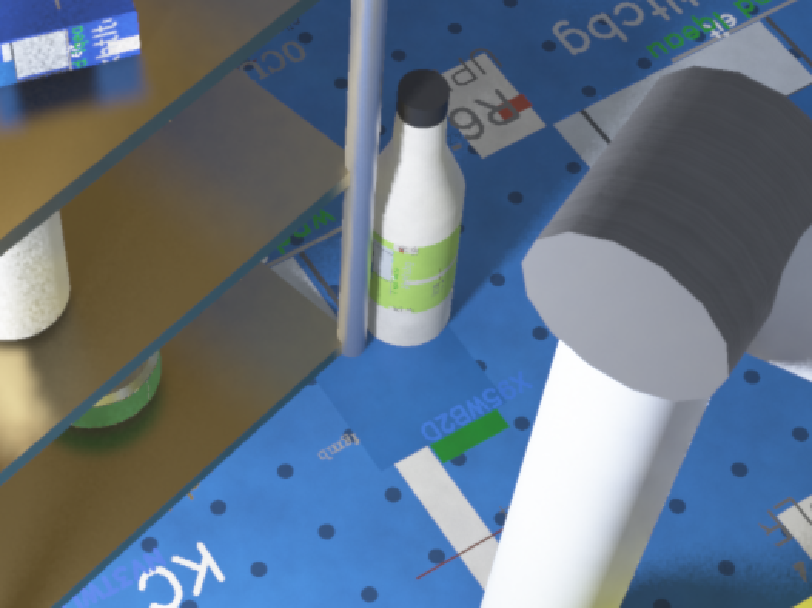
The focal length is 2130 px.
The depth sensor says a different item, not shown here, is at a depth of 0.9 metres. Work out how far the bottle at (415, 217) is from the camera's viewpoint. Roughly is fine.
1.3 metres
